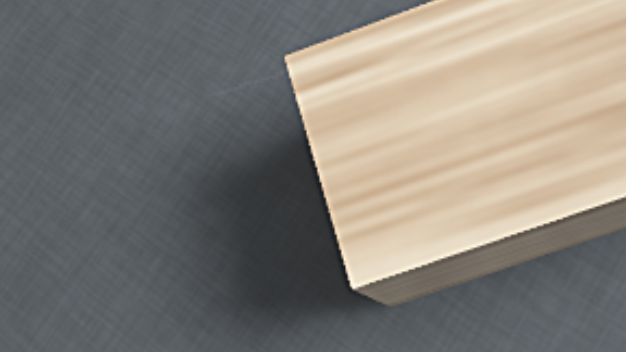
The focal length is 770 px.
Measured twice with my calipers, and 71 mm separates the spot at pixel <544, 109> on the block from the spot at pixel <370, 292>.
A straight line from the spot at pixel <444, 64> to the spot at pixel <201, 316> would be 131 mm long.
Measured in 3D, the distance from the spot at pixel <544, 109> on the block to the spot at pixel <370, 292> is 71 mm.
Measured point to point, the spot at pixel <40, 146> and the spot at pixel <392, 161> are 168 mm apart.
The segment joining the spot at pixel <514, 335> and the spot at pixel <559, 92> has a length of 89 mm.
